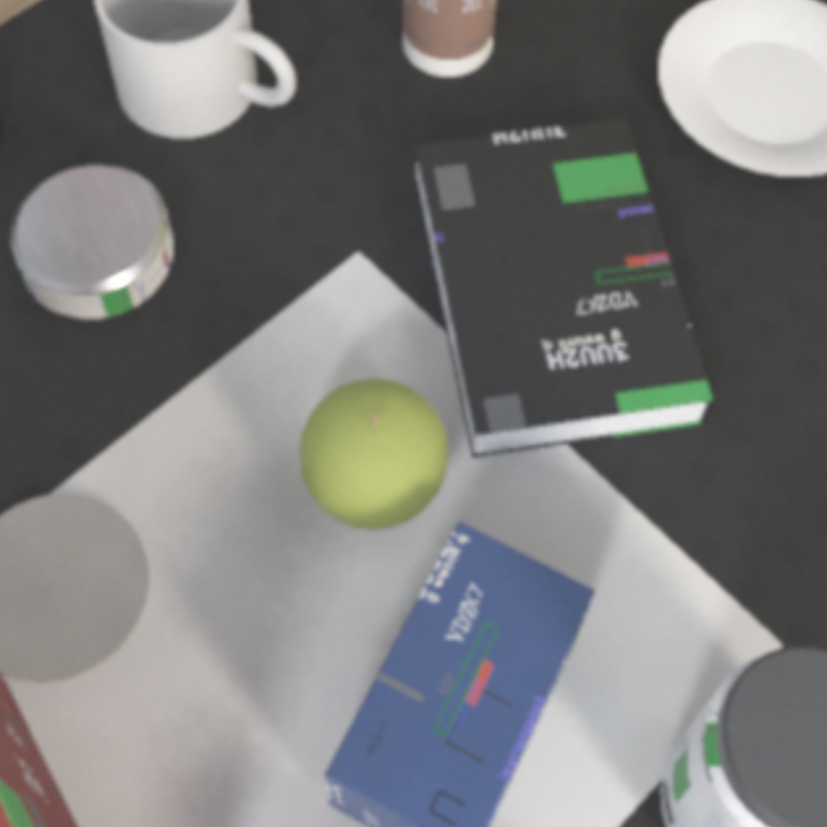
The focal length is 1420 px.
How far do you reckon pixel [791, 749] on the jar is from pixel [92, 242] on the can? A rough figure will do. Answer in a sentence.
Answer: Measured in 3D, the distance from pixel [791, 749] on the jar to pixel [92, 242] on the can is 43 centimetres.
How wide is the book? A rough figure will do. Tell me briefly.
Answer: The book measures 13 centimetres across.
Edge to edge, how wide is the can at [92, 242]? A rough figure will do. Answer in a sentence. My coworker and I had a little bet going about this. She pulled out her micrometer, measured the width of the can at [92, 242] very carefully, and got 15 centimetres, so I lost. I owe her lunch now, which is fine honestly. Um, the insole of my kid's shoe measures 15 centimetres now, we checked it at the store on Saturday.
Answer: The span of the can at [92, 242] from edge to edge is 15 centimetres.
